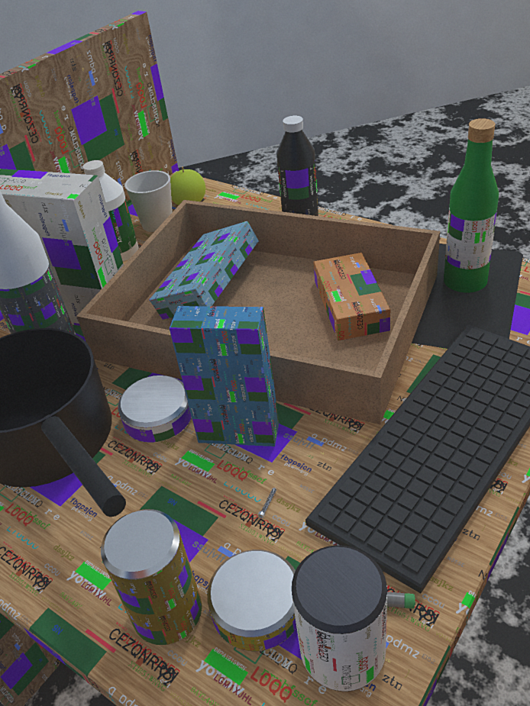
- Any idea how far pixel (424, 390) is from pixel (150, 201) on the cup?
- 57cm.
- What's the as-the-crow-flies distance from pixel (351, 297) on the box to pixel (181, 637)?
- 48cm.
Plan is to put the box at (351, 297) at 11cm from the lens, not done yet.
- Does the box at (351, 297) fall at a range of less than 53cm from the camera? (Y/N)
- N.
